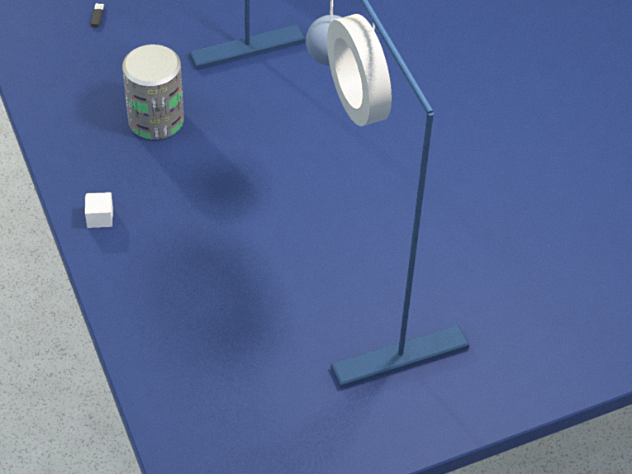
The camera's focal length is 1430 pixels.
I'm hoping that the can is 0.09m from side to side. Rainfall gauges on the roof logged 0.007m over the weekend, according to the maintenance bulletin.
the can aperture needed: 0.07m
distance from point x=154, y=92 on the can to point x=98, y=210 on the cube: 0.17m
